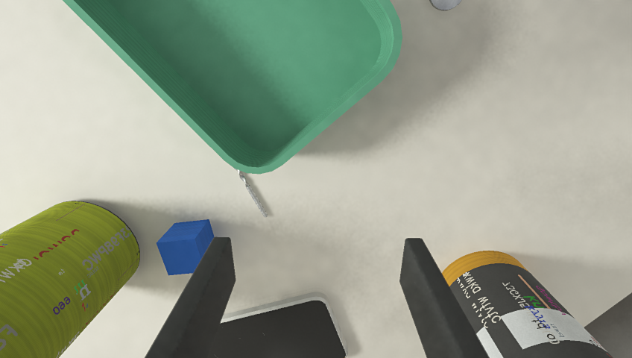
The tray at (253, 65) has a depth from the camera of 17.4 centimetres.
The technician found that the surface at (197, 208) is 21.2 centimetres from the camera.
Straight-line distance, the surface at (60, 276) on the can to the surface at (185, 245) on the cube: 6.2 centimetres.
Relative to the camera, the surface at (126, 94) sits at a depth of 18.5 centimetres.
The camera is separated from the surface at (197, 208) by 21.2 centimetres.
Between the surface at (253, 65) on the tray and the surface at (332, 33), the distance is 4.9 centimetres.
